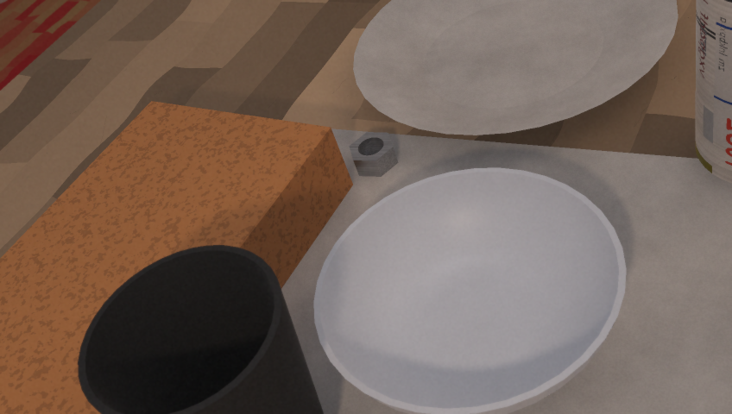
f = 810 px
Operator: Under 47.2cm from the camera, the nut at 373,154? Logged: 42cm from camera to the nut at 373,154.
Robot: yep
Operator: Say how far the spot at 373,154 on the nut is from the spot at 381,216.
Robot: It comes to 6.9cm.
